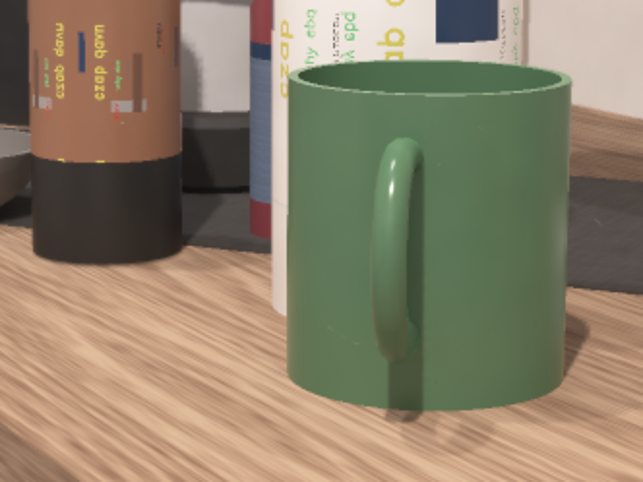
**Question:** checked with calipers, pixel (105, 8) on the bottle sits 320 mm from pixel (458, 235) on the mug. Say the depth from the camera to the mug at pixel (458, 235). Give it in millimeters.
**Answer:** Relative to the camera, the mug at pixel (458, 235) sits at a depth of 837 mm.

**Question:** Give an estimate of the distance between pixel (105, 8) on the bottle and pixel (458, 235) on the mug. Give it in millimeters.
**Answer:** The distance from pixel (105, 8) on the bottle to pixel (458, 235) on the mug is 320 mm.

